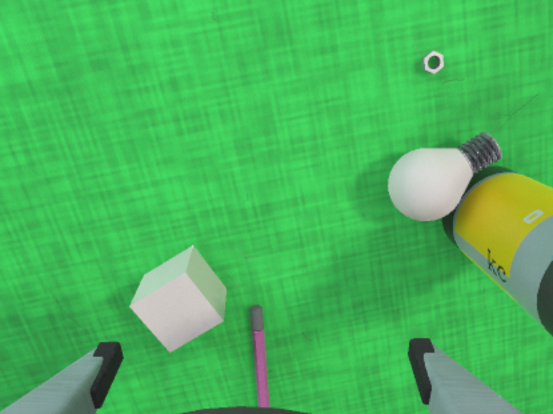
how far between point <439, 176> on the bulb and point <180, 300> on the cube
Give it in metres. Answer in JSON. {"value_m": 0.139}
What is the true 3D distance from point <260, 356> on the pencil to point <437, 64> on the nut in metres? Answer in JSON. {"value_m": 0.19}
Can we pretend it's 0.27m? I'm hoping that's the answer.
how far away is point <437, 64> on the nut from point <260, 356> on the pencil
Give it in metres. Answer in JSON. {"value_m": 0.19}
